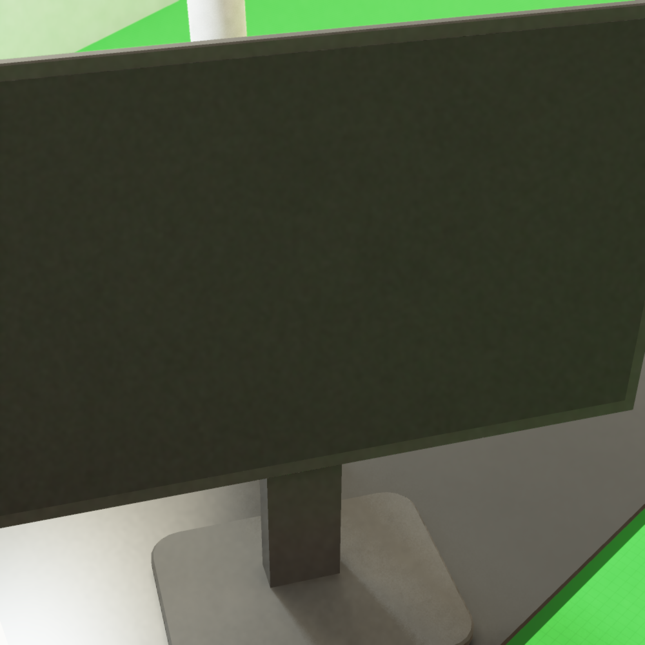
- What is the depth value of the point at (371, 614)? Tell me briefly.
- 82.3cm or so.
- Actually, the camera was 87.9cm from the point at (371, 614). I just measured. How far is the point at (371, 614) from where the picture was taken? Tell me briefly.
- That's 87.9cm.
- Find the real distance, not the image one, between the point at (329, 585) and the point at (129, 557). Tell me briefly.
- Straight line: 17.4cm.
